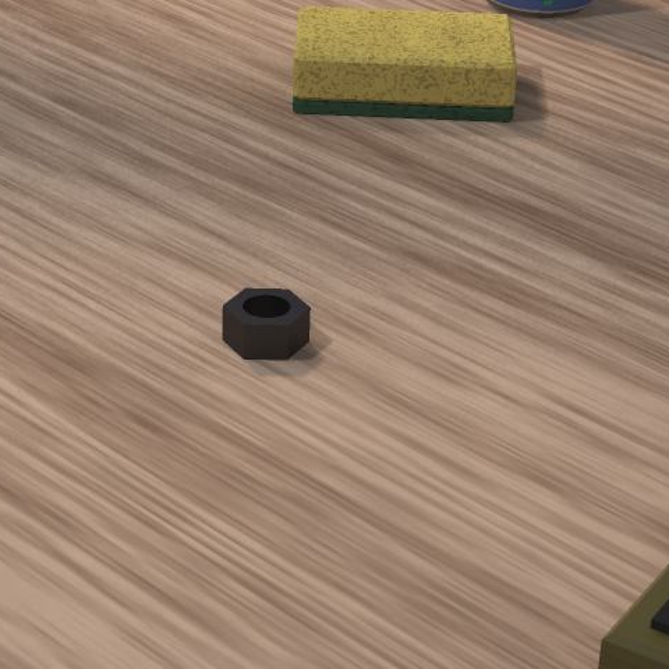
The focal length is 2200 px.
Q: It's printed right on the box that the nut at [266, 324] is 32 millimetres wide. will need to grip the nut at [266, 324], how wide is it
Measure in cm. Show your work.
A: True span ≈ 3.2 cm (from the question)
No estimate is needed, so the answer is 3.2 cm.
